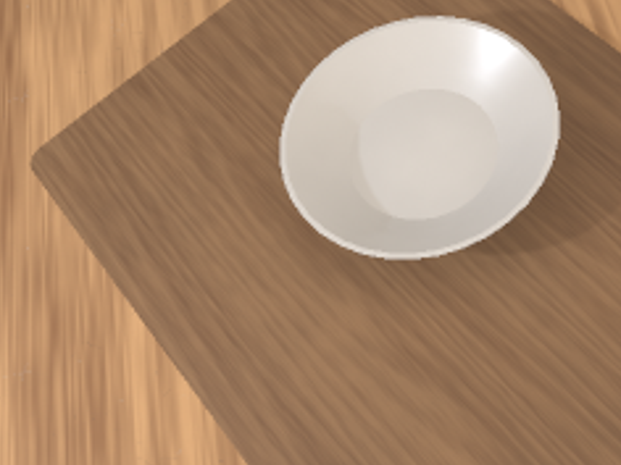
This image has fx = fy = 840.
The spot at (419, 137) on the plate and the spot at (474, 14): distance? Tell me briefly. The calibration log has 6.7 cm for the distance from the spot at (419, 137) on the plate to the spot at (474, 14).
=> 6.7 cm
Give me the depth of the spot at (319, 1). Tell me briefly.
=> 39.4 cm.
